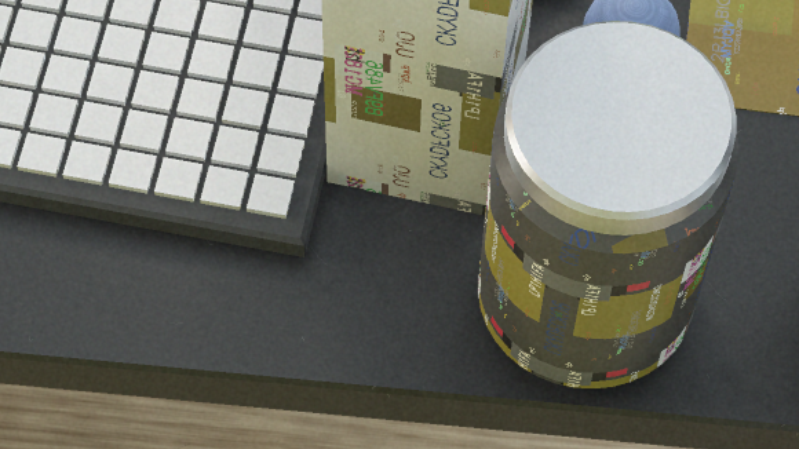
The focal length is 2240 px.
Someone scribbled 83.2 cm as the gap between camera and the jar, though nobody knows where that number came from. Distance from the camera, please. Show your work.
Physical size ≈ 8.2 cm
Endpoints: (488, 192), (723, 217)
Apparent size = √((723 - 488)² + (217 - 192)²) = 236 px
Depth = focal length × physical size / apparent size = 2240 × 8.2 / 236 = 77.8 cm
